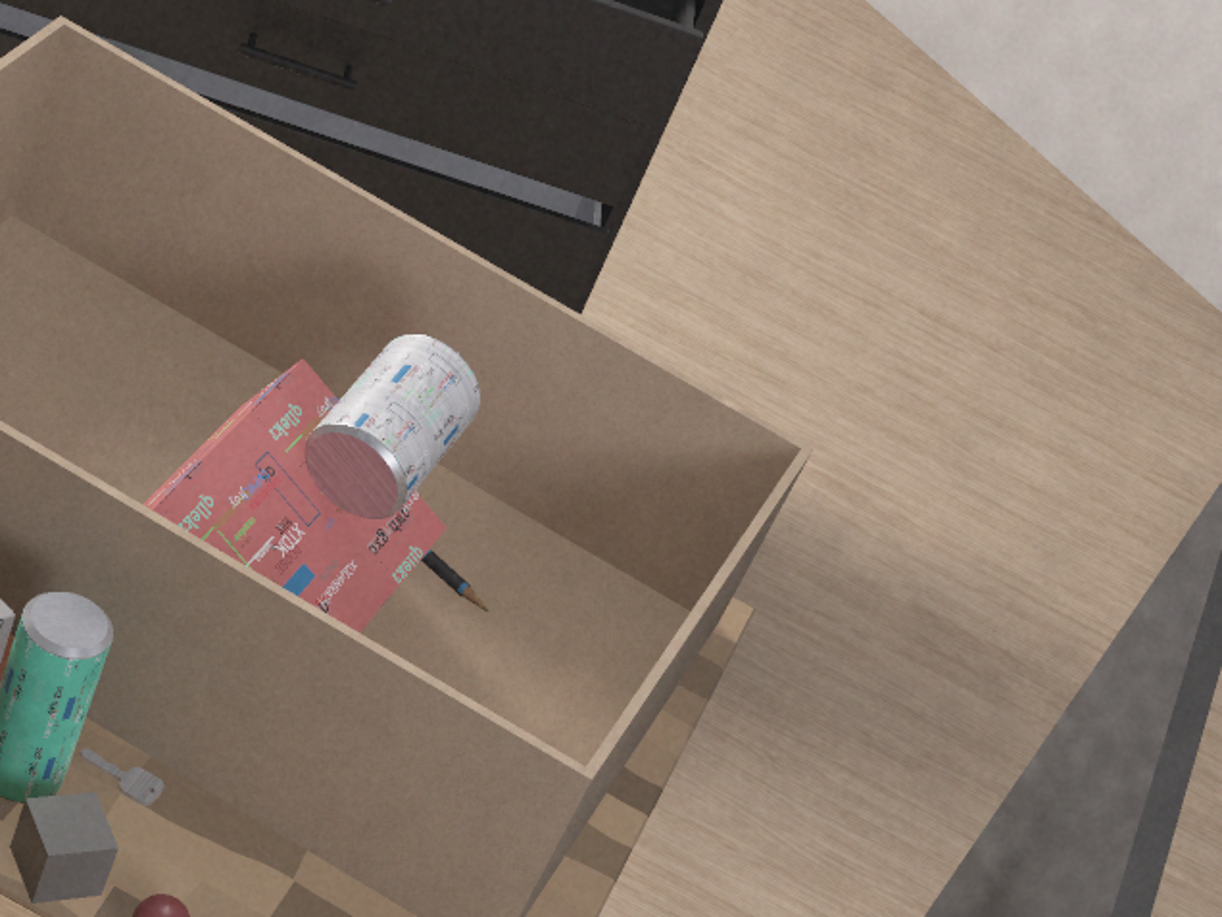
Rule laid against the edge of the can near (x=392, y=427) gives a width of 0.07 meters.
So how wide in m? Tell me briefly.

0.07 meters

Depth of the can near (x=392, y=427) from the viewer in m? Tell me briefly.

The depth is 1.79 meters.

